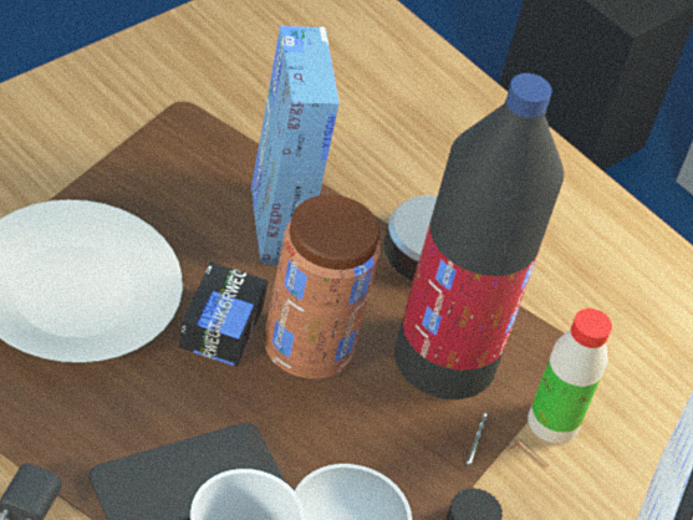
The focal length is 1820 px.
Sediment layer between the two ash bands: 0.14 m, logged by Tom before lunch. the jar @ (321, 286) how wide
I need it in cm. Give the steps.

Depth ≈ 143.5 cm
Endpoints: (277, 277), (367, 295)
Apparent size = √((367 - 277)² + (295 - 277)²) = 92 px
Actual size = depth · apparent size / focal length = 143.5 · 92 / 1820 = 7.3 cm
